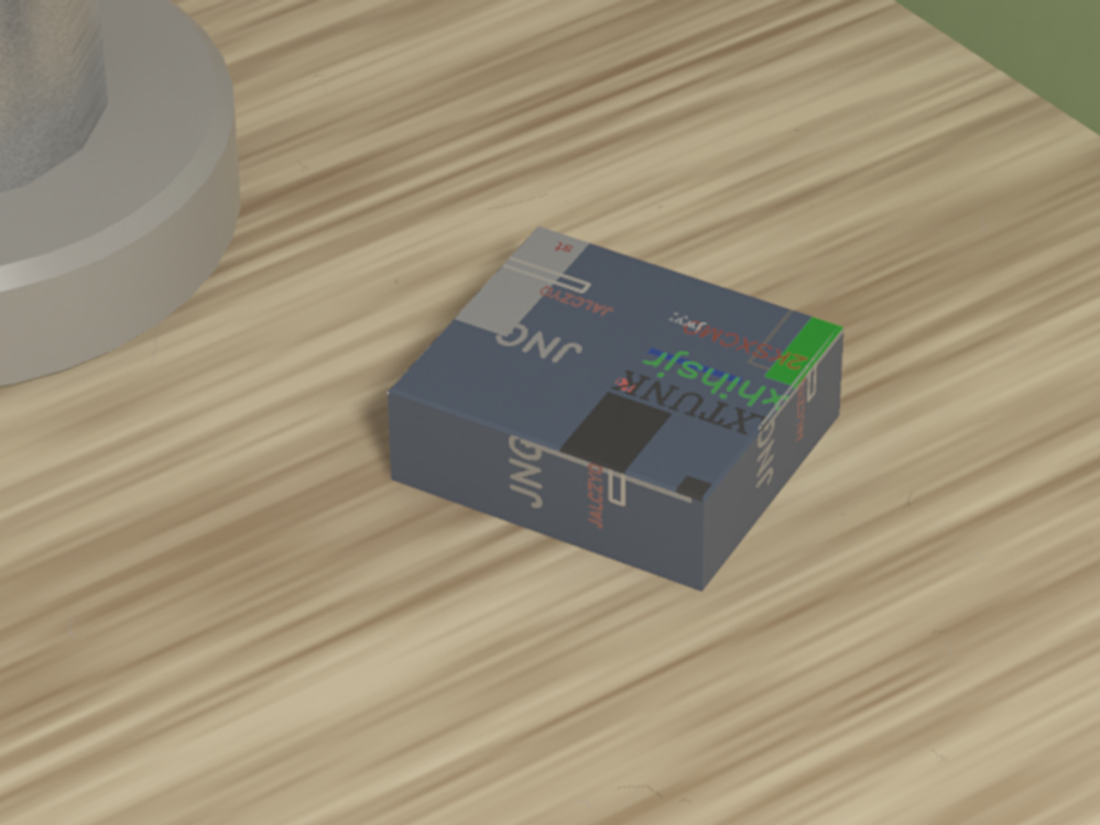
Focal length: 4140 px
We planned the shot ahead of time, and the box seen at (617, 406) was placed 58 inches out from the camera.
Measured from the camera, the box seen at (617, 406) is 58 inches away.
